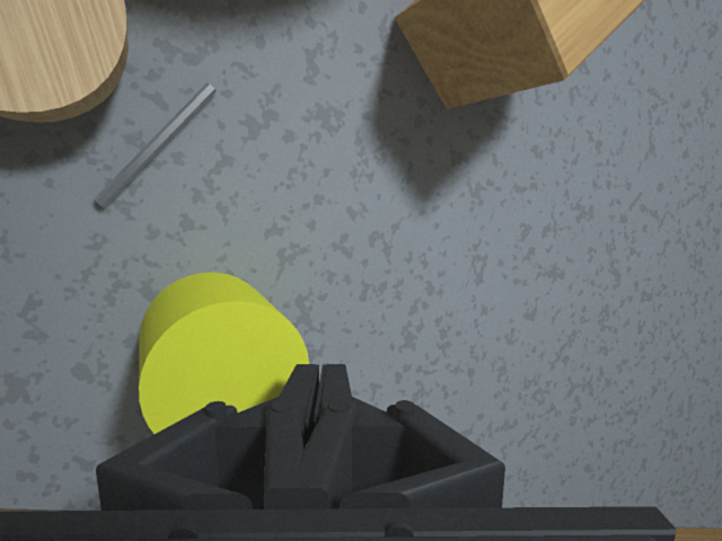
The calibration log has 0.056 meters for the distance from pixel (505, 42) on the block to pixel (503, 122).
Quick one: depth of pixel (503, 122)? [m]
Measured from the camera, pixel (503, 122) is 0.173 meters away.
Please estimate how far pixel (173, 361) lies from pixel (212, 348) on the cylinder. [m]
As the crow flies, pixel (212, 348) on the cylinder to pixel (173, 361) is 0.009 meters.
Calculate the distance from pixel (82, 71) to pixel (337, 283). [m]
The direct distance between pixel (82, 71) and pixel (337, 283) works out to 0.091 meters.
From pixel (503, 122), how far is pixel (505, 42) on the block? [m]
Between pixel (505, 42) on the block and pixel (503, 122), the distance is 0.056 meters.
